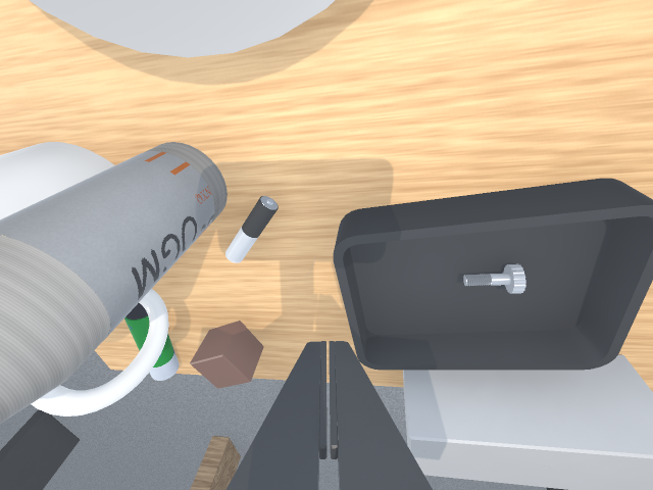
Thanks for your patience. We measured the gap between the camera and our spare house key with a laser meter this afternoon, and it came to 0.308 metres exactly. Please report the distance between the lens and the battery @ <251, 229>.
0.156 metres

